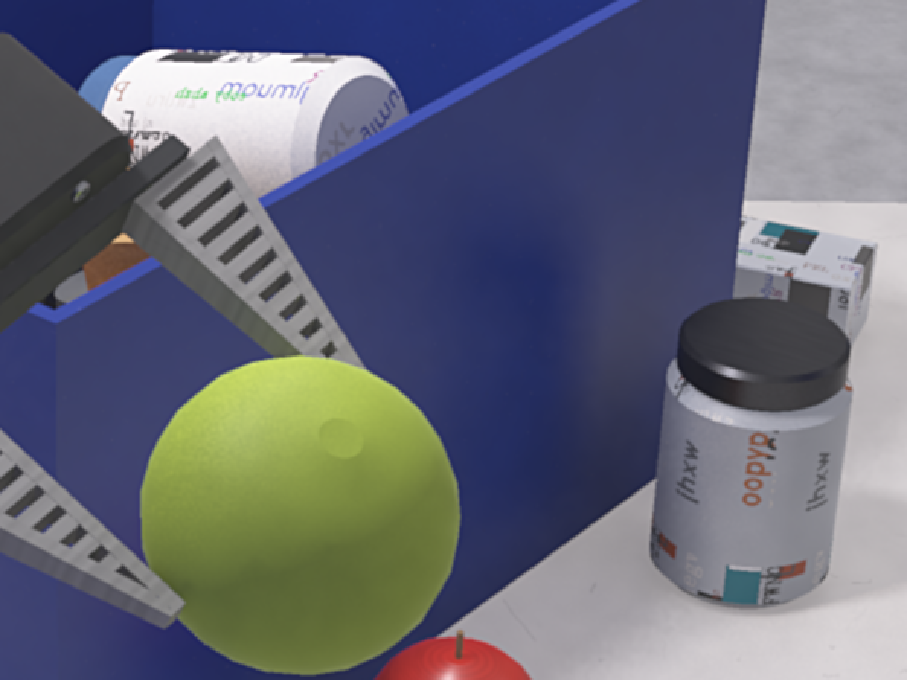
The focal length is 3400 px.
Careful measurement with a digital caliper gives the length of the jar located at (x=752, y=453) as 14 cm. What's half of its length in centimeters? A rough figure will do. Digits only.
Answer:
7
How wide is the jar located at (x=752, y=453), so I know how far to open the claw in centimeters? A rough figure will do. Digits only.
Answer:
8
